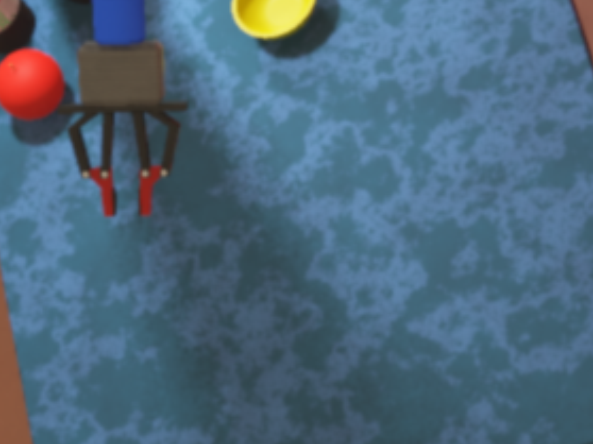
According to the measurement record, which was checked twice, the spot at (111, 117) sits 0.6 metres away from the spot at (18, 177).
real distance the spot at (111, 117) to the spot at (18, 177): 0.6 metres.
